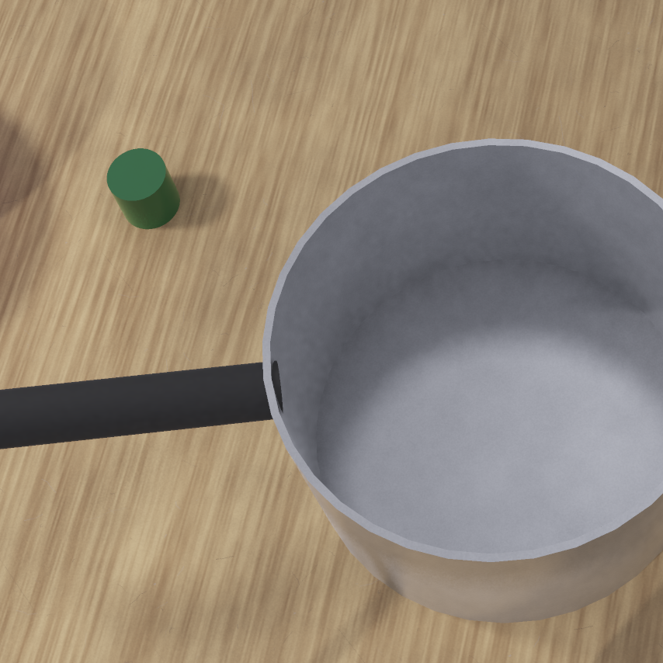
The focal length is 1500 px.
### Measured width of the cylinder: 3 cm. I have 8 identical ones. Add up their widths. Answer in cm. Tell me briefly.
That would be 24 cm.

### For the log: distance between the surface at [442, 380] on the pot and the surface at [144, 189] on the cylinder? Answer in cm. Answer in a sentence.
As the crow flies, the surface at [442, 380] on the pot to the surface at [144, 189] on the cylinder is 18 cm.

